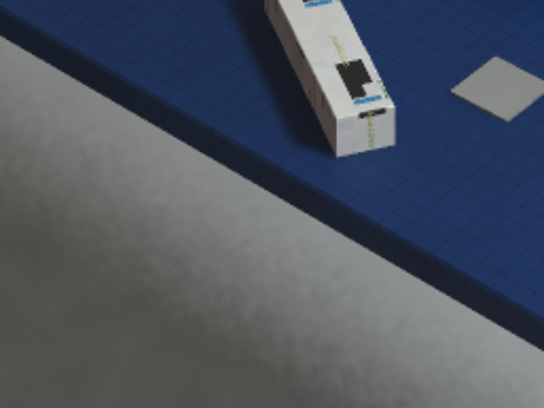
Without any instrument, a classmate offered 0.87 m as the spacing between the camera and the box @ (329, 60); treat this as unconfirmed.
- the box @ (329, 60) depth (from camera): 2.55 m.
